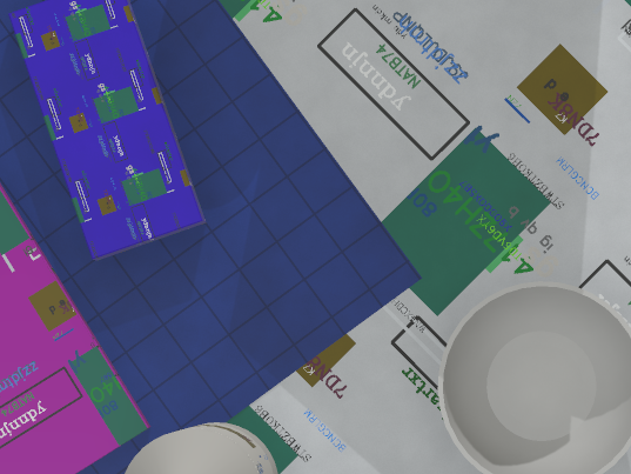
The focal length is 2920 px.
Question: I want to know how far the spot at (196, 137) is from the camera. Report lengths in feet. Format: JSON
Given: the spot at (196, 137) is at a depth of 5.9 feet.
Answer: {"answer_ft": 5.9}

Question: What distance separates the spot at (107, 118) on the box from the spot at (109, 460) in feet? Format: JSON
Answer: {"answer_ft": 0.7}

